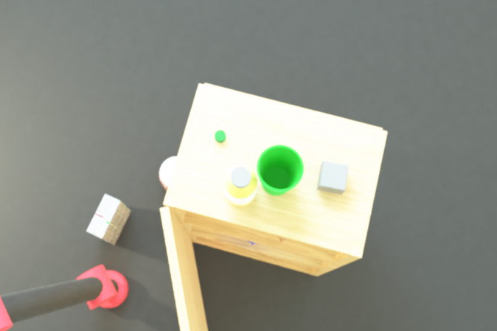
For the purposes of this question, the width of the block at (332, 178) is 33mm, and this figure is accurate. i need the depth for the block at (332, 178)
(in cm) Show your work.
Physical size = 3.3 cm (given)
Opposite edges: (318, 175), (346, 179)
Size in the image = sqrt((346 - 318)**2 + (179 - 175)**2) = 28 px
Focal length ~ 690 px
Distance from the camera = focal length * physical size / size in the image = 690 * 3.3 / 28 = 81.3 cm
